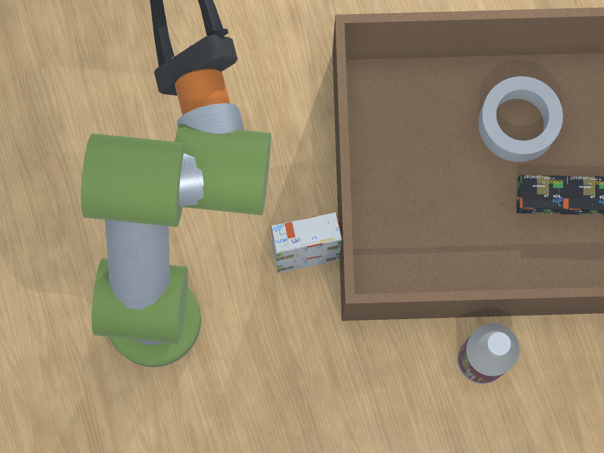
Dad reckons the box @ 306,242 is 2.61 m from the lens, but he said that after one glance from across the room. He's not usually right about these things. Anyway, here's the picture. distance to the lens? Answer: The depth is 2.01 m.
